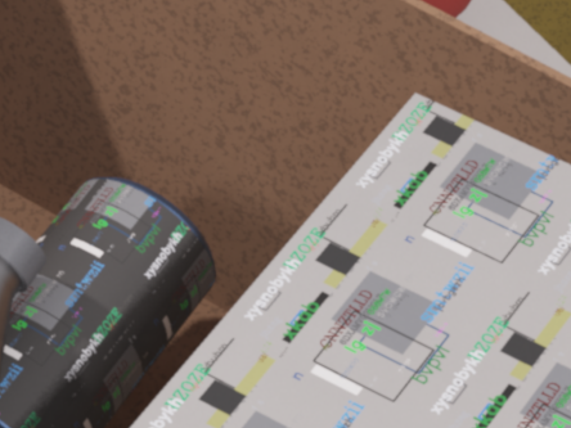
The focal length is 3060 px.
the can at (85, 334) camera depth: 46 inches
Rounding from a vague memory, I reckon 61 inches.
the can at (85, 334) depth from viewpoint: 46 inches
